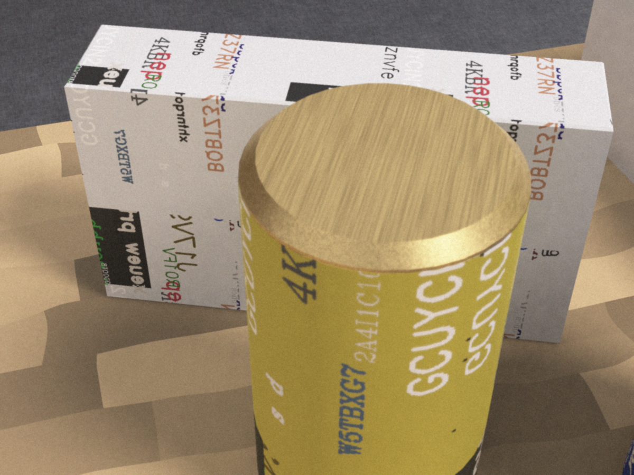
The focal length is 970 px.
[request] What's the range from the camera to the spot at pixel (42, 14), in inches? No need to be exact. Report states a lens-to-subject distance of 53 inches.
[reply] 53 inches.
